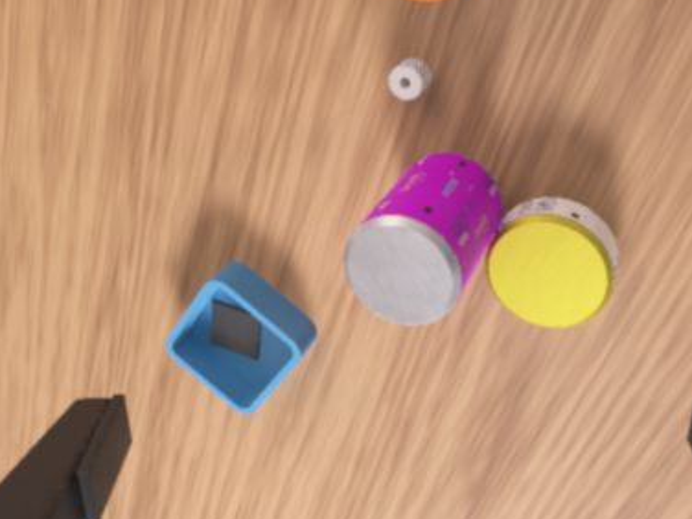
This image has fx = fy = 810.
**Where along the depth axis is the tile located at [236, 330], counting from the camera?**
698 mm.

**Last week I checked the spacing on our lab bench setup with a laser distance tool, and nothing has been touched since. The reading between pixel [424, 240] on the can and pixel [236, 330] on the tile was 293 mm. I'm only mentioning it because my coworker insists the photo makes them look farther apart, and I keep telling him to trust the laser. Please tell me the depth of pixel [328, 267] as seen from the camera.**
654 mm.

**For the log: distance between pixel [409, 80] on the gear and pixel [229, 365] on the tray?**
339 mm.

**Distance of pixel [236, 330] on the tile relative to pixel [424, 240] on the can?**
293 mm.

